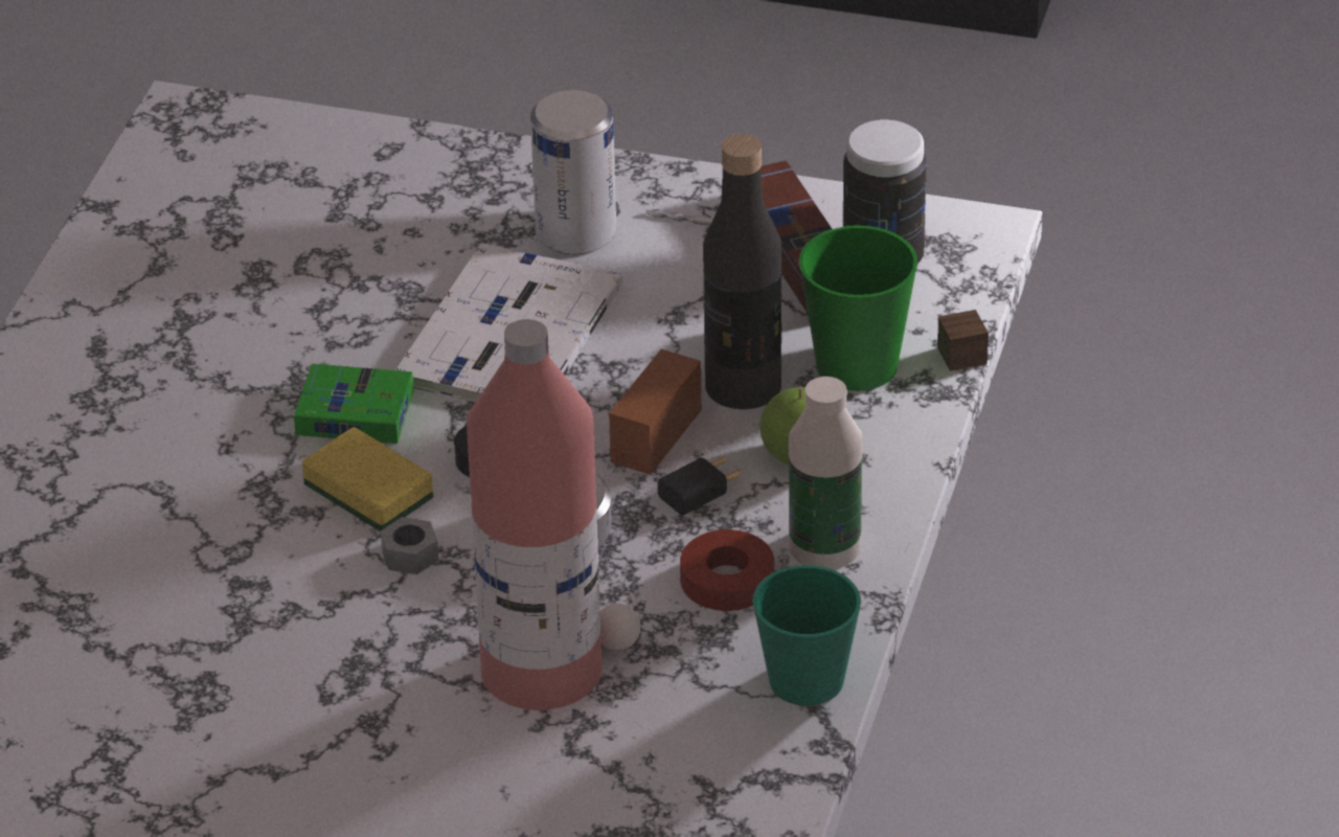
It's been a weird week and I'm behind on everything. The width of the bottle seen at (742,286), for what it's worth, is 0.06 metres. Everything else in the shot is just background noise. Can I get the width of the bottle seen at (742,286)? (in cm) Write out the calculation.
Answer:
Real size: about 6.0 cm (from the question)
There's nothing to calculate: the width is 6.0 cm.
